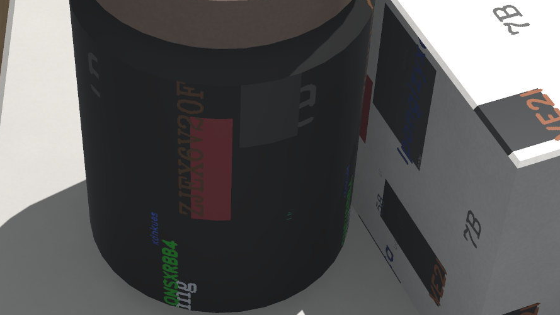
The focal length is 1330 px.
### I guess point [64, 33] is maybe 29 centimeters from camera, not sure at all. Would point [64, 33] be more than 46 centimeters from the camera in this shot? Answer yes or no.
no

